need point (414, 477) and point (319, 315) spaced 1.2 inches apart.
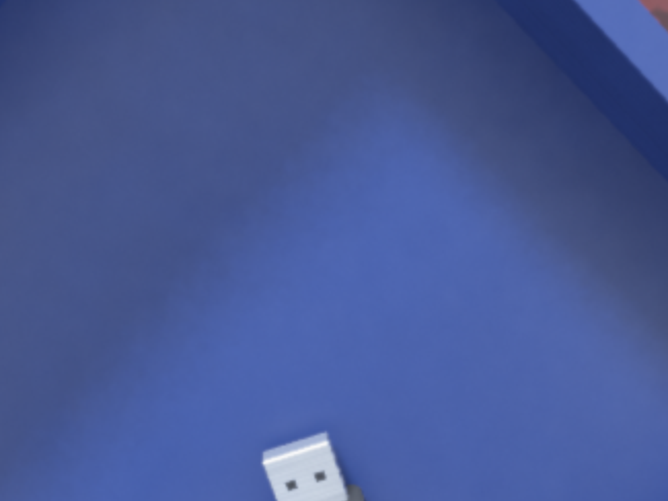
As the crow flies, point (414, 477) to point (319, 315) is 1.4 inches.
